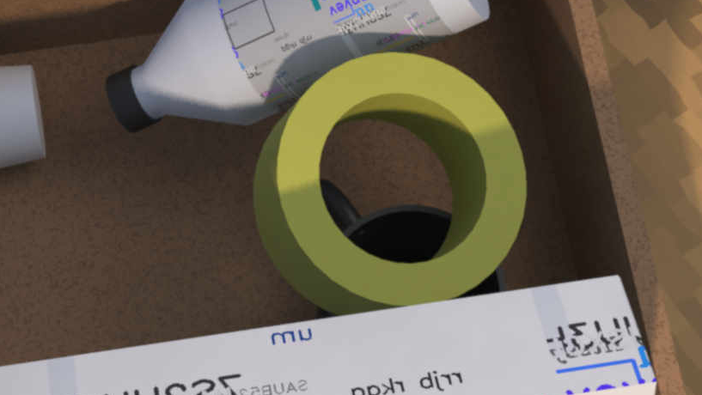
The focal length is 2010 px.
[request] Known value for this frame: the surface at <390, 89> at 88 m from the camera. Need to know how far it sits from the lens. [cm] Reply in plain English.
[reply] Roughly 88.1 centimeters. The 88 m figure must have the wrong number or unit.
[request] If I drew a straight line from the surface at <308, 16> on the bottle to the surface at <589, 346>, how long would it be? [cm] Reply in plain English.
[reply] That's roughly 21.7 centimeters.
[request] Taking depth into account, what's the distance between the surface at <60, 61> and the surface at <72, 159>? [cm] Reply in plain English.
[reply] Estimated: 5.5 centimeters.
